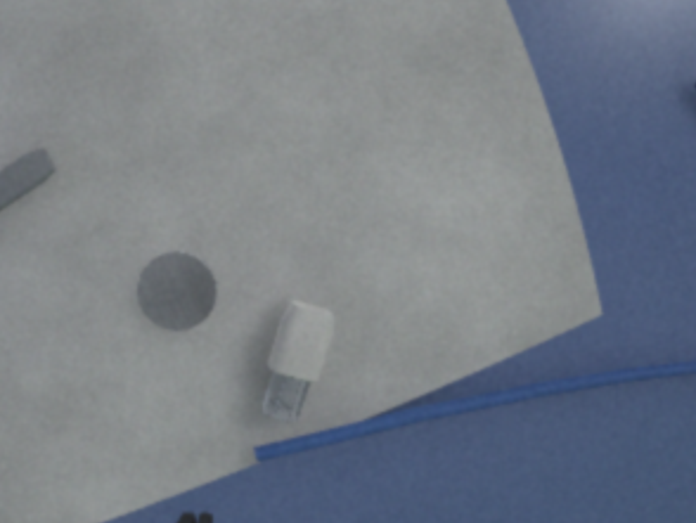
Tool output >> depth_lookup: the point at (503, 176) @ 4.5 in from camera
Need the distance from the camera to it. 4.5 in
